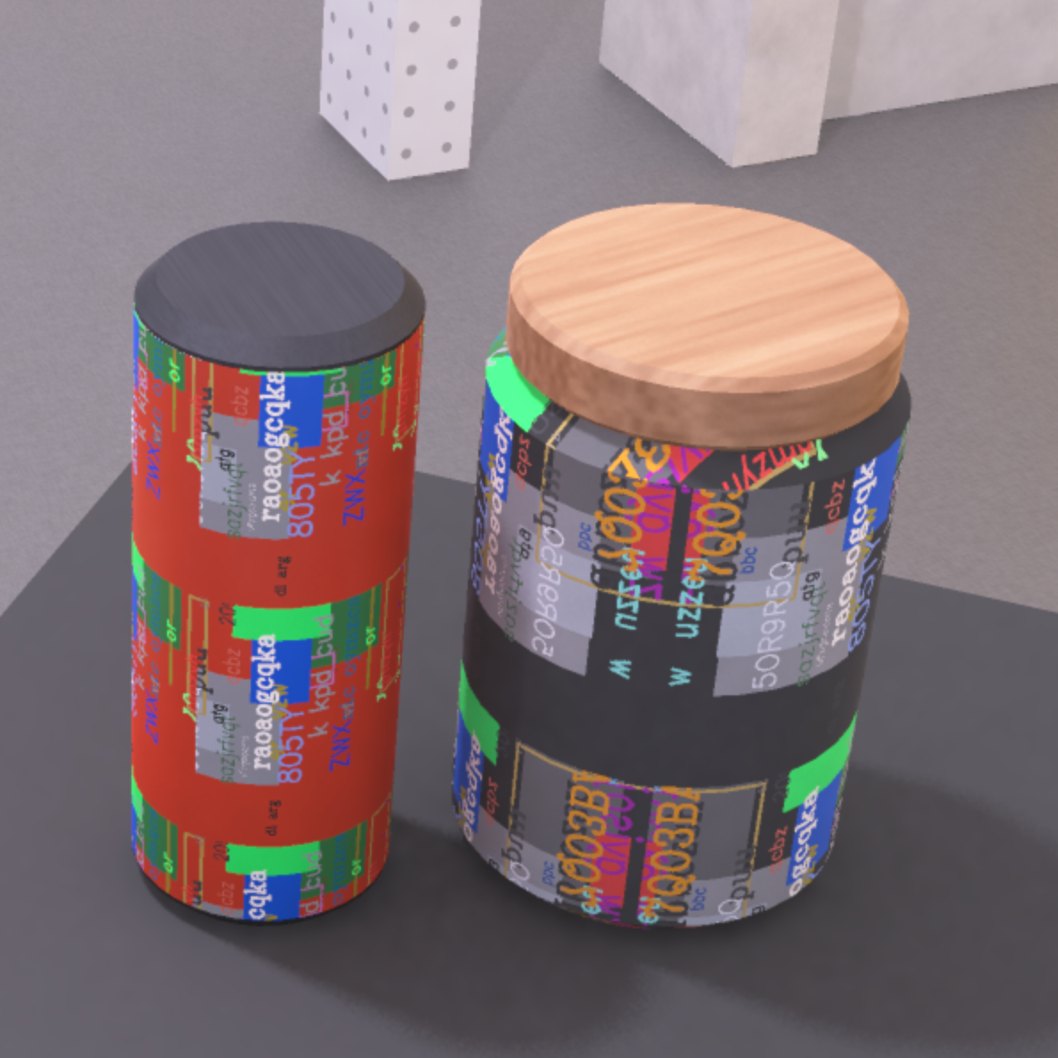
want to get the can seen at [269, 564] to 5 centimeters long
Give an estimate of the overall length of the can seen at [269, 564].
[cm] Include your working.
Depth ~ 53.8 cm
Endpoints: (274, 925), (279, 223)
Span in pixels = sqrt((279 - 274)**2 + (925 - 223)**2) = 702 px
Focal length ~ 2800 px
Physical span = depth * span in pixels / focal length = 53.8 * 702 / 2800 = 13.5 cm
